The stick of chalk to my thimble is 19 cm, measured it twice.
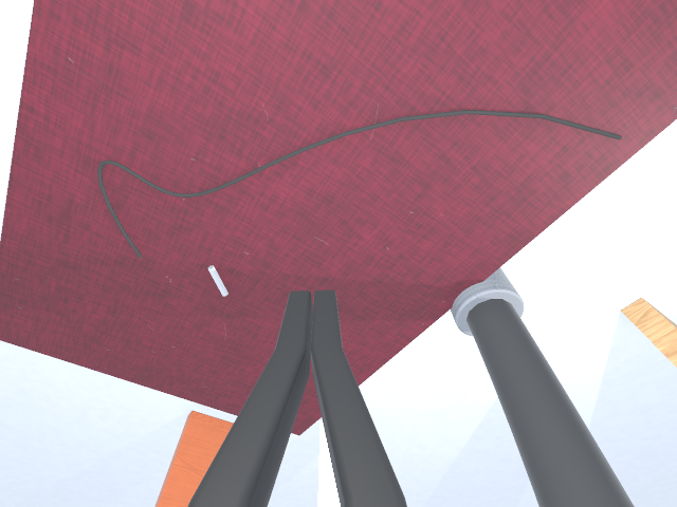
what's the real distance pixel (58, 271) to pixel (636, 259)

171.8 cm

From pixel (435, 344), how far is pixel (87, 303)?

139.2 cm

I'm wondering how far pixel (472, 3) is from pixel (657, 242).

144.9 cm

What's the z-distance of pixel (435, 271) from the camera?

42.9 cm

